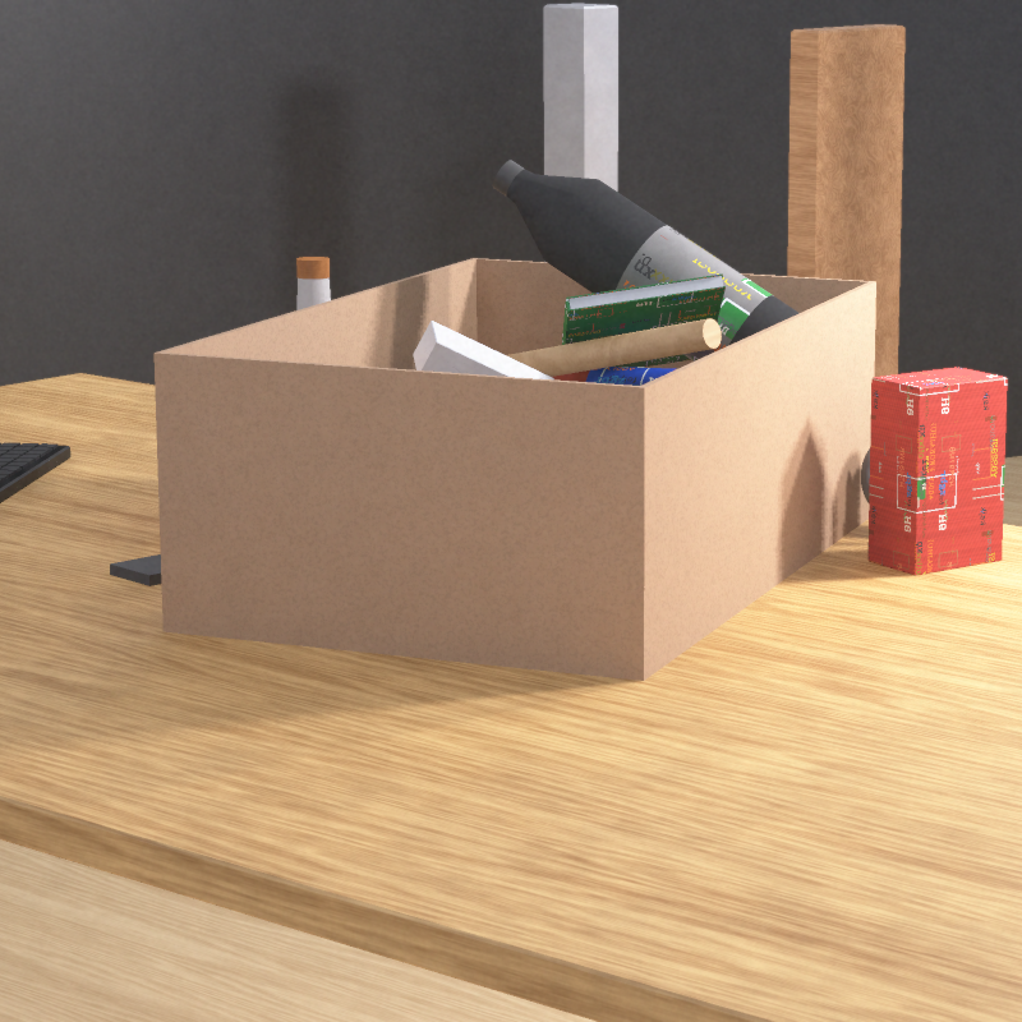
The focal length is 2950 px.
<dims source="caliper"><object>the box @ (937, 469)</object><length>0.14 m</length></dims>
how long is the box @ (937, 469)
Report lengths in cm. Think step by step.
Real size = 14.0 cm (your figure)
There's nothing to calculate: the length is 14.0 cm.
